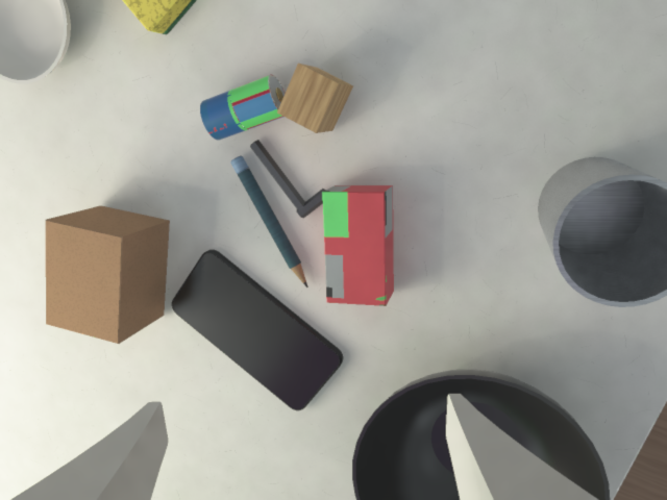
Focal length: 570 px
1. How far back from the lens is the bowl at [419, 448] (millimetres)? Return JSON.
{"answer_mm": 488}
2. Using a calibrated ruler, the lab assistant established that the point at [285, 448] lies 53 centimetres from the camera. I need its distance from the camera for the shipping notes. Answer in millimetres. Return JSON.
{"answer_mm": 530}
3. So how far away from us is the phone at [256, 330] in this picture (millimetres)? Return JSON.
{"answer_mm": 499}
